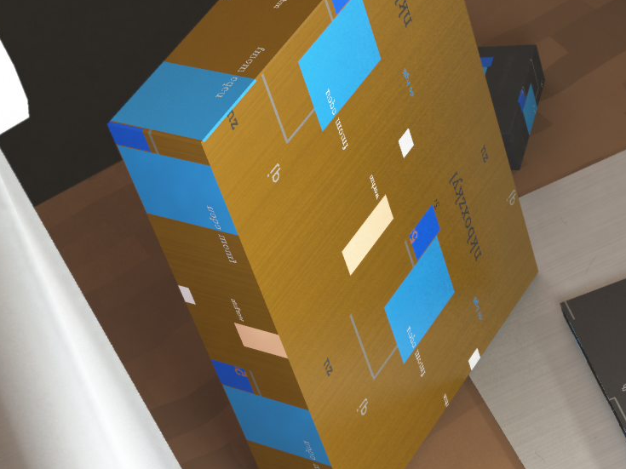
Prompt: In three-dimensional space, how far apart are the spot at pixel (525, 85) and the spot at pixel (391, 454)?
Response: 11.2 in.

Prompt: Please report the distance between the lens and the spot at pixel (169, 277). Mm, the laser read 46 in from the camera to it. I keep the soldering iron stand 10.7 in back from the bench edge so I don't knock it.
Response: 46 in.

